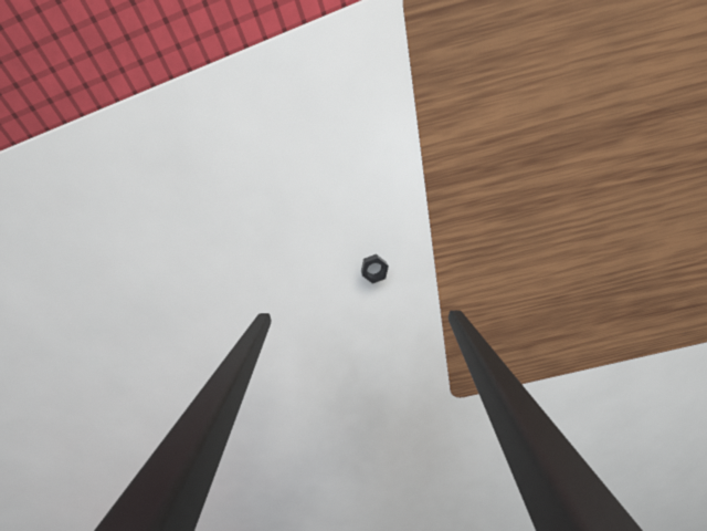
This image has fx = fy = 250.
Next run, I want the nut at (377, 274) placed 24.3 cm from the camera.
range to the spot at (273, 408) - 25.5 cm
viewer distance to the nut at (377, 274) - 20.6 cm
